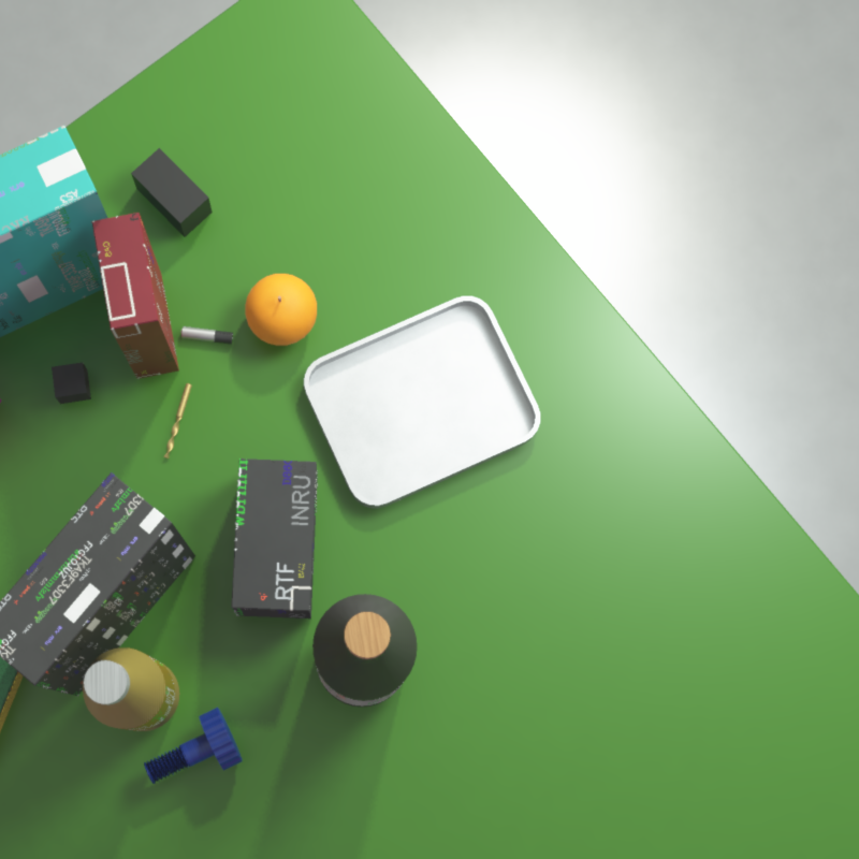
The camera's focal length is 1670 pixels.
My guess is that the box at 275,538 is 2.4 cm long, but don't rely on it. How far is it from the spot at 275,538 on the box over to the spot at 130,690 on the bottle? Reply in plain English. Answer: ~20.4 cm
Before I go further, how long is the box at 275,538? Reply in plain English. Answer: close to 12.5 cm
